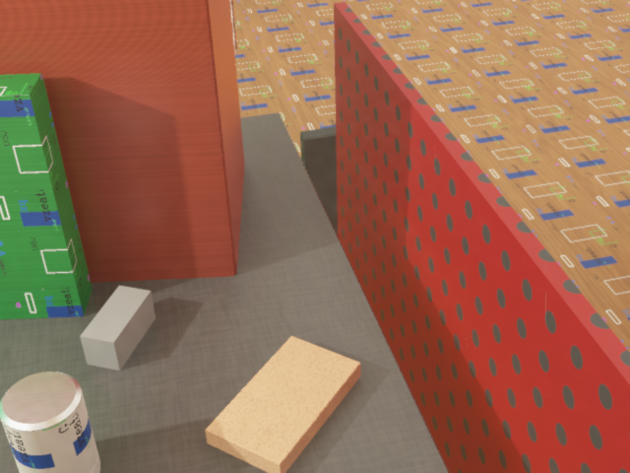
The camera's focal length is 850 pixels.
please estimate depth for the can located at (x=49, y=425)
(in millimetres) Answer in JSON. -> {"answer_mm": 753}
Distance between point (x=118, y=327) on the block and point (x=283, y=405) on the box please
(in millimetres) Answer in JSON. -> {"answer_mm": 217}
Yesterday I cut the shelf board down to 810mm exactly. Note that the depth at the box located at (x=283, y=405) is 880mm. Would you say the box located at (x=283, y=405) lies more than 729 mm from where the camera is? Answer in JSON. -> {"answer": true}
